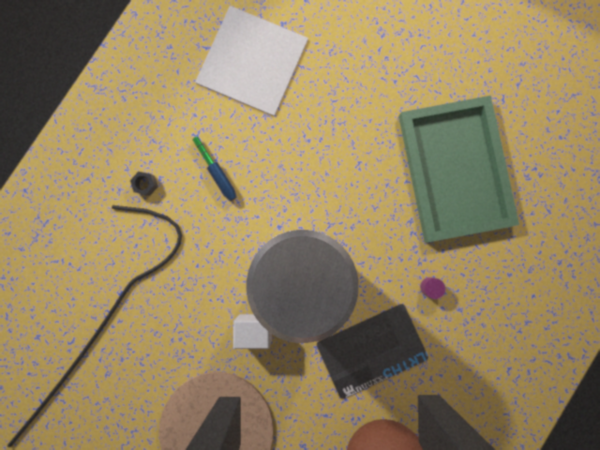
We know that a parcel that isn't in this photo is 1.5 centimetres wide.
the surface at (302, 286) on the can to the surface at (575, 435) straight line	142.4 centimetres.
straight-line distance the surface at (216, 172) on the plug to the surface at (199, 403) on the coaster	20.2 centimetres.
